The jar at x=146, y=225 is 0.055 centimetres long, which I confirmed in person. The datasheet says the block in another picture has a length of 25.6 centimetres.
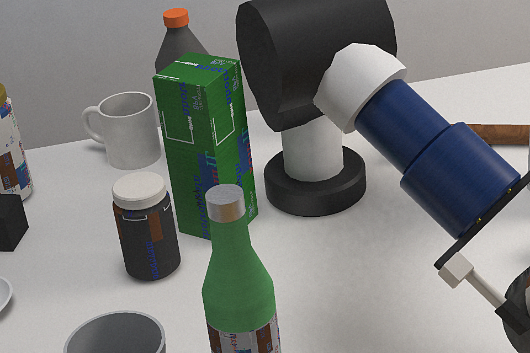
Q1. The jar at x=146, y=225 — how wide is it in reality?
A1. approximately 6 centimetres

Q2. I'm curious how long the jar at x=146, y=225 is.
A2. I think there's been a mix-up: it looks like 11.8 centimetres, not 0.055 centimetres.

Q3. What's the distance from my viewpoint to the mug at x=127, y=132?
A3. approximately 123.9 centimetres

